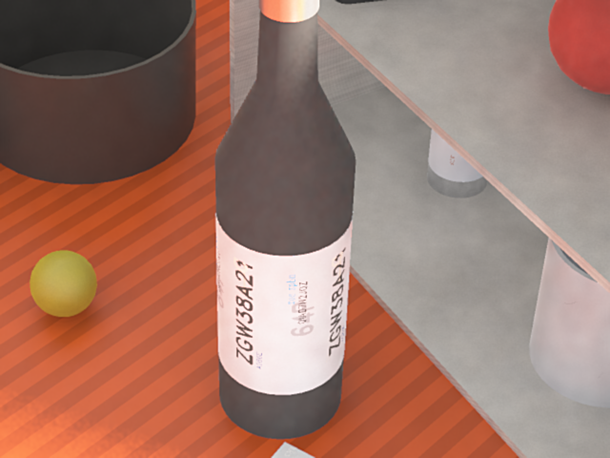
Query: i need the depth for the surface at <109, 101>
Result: That's 1027 millimeters.
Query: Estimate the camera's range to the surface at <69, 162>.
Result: Close to 1058 millimeters.
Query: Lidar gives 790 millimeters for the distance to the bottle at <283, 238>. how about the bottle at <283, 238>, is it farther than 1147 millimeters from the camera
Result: no
